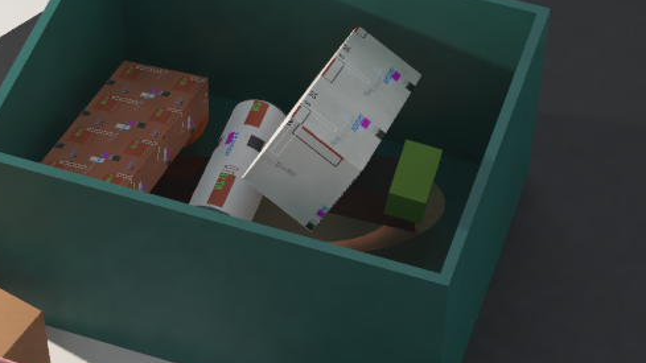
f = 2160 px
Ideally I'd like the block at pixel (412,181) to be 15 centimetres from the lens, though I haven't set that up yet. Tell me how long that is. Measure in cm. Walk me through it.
Distance from the camera ≈ 177.8 cm
Edges: (401, 217), (424, 145)
Size in the image = √((424 - 401)² + (217 - 145)²) = 76 px
Real size = distance from the camera × size in the image / focal length = 177.8 × 76 / 2160 = 6.3 cm
